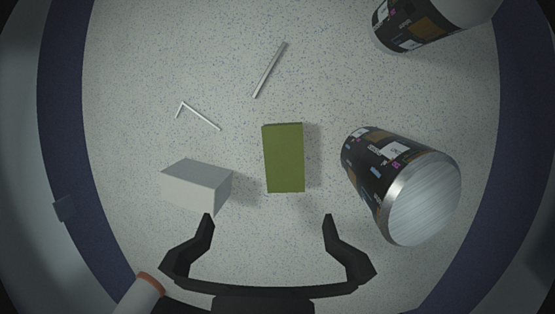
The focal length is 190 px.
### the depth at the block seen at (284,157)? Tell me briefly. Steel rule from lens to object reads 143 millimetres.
From what you told me, 143 millimetres.

